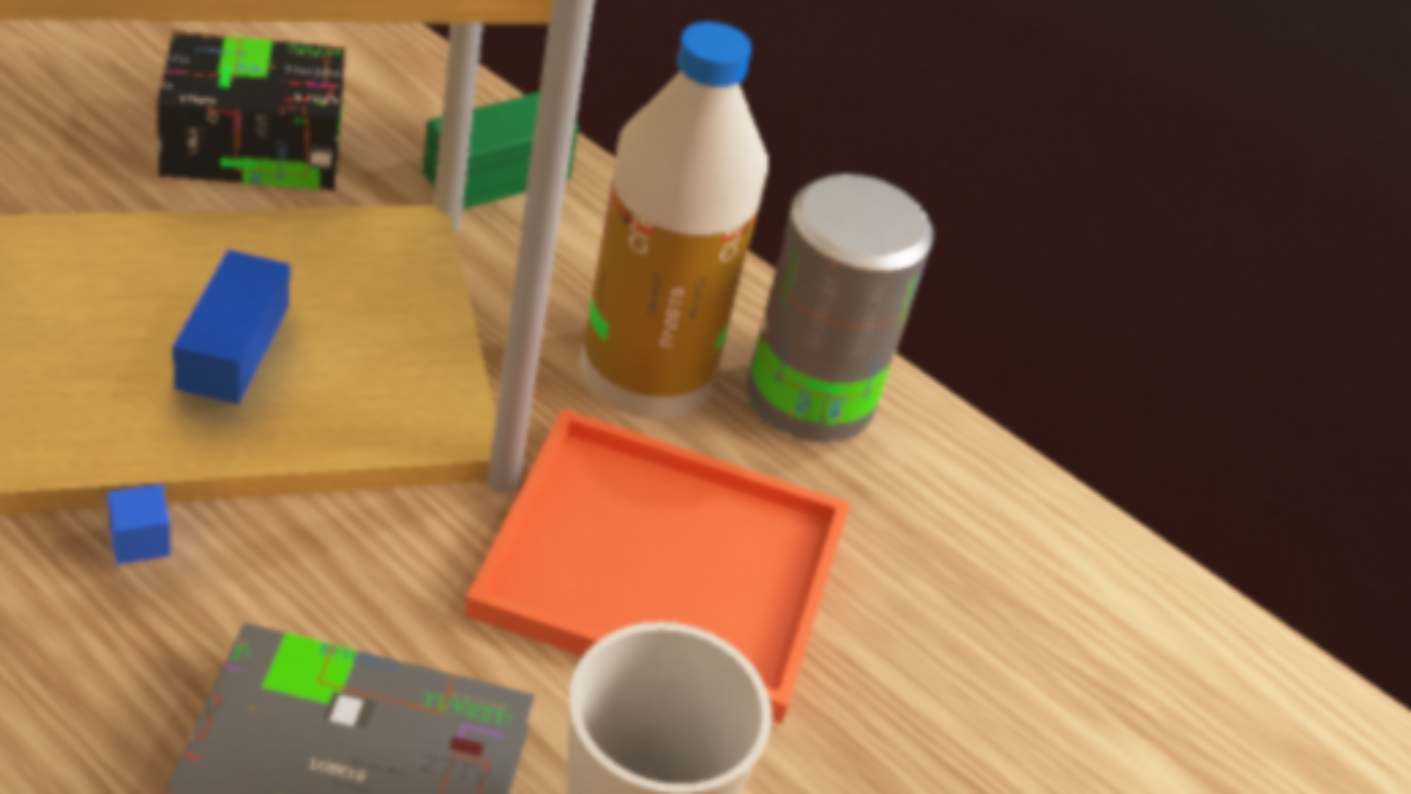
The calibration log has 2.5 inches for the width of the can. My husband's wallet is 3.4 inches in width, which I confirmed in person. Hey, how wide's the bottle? 2.5 inches
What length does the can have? 5.2 inches
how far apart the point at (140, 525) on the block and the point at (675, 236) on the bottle 10.2 inches
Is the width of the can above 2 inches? Yes
